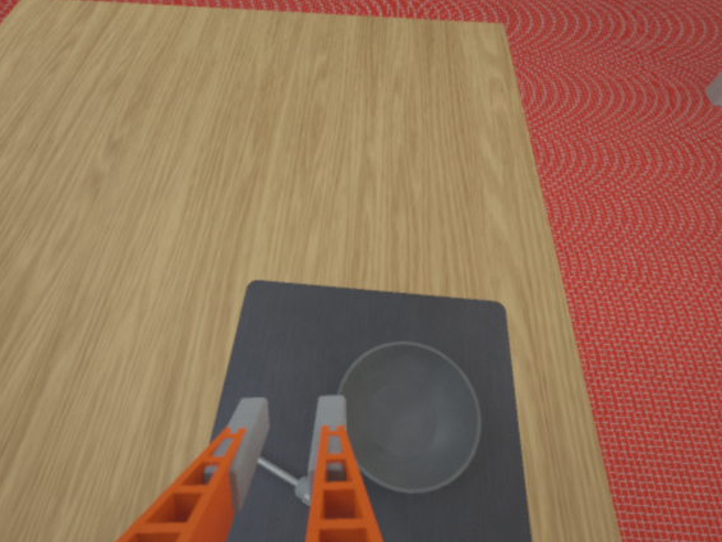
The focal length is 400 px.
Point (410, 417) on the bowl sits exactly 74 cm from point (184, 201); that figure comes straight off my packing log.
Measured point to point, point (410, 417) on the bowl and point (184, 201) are 74 cm apart.
